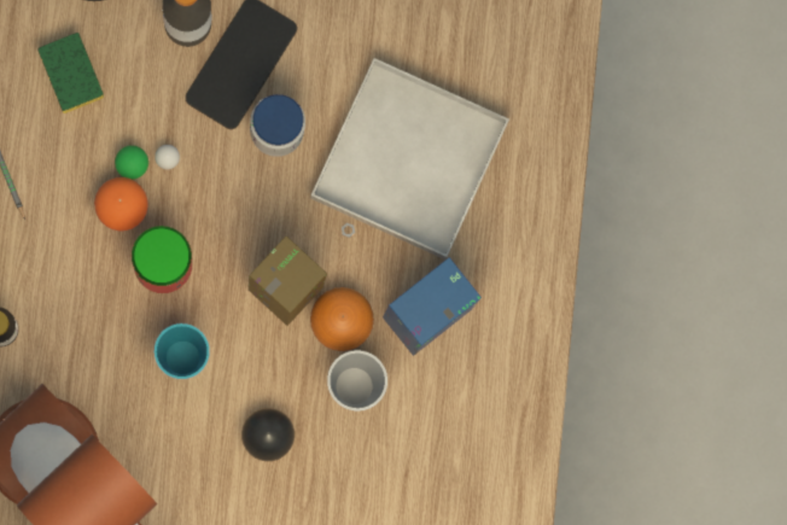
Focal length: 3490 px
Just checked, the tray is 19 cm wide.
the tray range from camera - 447 cm
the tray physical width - 19 cm
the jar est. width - 7 cm
